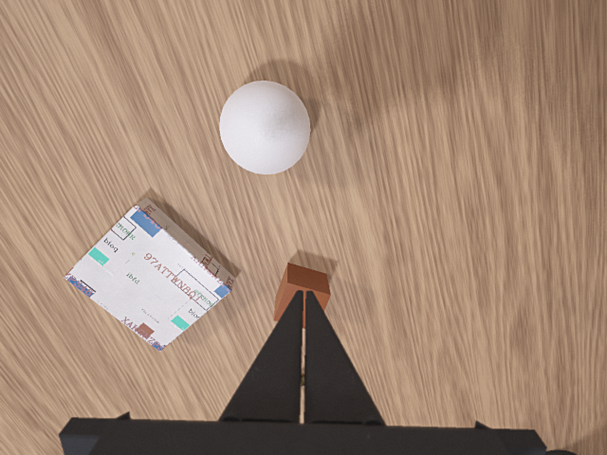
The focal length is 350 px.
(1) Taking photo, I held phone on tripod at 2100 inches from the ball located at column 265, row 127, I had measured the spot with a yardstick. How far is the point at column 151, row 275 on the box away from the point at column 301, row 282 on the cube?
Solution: 5.2 inches
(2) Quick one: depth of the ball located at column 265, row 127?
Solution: That 2100 inches doesn't fit this picture. I'd estimate 8.9 inches.
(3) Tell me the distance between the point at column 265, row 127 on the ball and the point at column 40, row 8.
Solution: 7.8 inches
